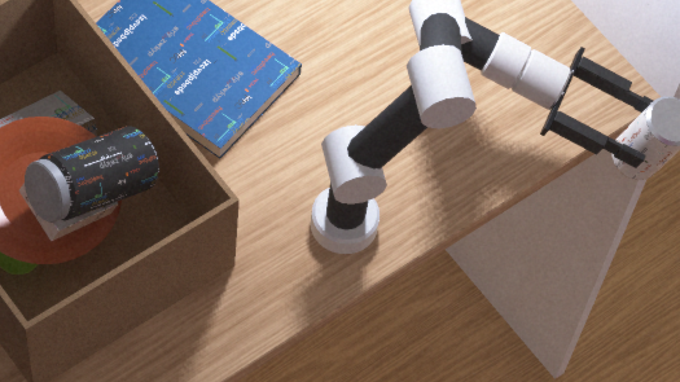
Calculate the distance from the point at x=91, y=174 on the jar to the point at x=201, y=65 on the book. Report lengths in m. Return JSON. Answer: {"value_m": 0.34}
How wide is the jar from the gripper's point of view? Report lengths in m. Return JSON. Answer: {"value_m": 0.08}
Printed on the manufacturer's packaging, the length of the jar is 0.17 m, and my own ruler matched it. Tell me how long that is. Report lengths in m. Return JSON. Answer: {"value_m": 0.17}
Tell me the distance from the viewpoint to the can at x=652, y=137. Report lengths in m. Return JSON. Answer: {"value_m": 2.62}
